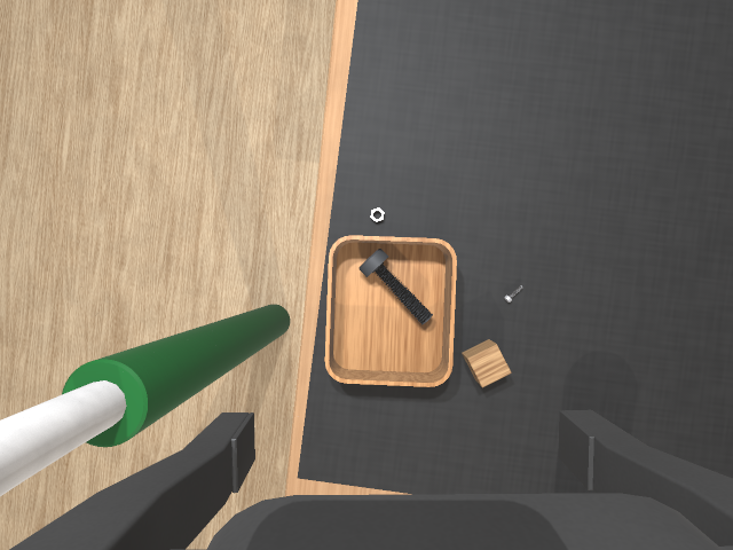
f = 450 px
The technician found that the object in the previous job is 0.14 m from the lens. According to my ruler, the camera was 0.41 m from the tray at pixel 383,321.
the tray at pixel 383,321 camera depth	0.41 m
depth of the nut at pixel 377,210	0.41 m
